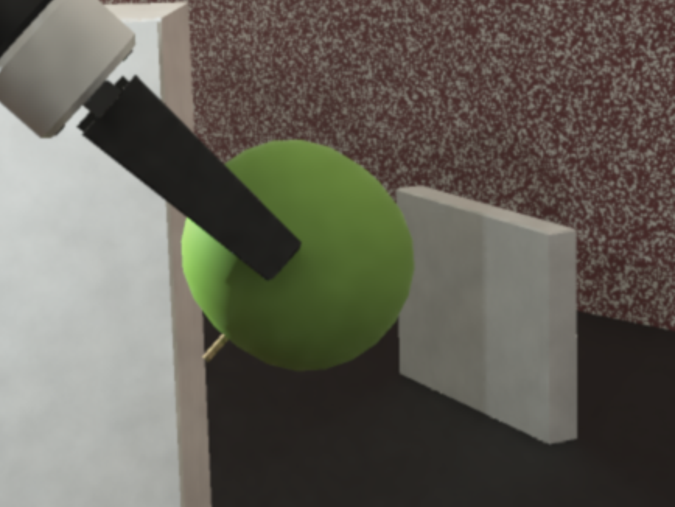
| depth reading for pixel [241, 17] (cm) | 520 |
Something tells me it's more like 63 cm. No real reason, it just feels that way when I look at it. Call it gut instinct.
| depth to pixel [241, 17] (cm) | 520 |
